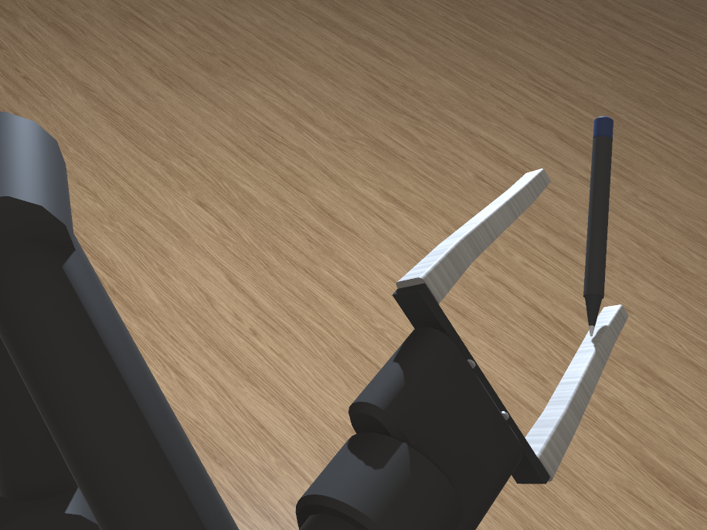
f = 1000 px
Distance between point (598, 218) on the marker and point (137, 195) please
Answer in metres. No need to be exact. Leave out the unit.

2.18

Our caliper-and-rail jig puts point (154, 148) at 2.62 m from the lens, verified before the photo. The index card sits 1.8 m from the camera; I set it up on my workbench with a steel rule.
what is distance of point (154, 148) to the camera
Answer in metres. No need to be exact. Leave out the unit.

2.62

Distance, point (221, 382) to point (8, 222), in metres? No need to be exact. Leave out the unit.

1.62

